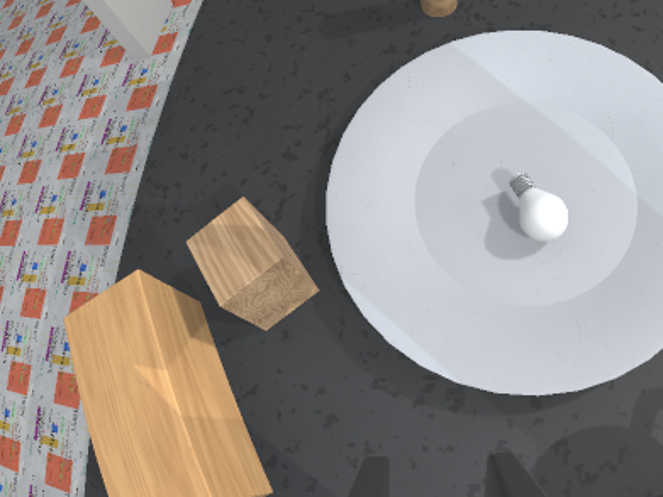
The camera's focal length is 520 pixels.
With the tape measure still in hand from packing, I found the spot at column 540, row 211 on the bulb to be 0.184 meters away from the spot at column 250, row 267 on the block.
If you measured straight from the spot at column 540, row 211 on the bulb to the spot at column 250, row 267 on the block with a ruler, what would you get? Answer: 0.184 meters
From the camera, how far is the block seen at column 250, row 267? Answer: ~0.319 meters
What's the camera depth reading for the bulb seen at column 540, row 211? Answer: ~0.31 meters
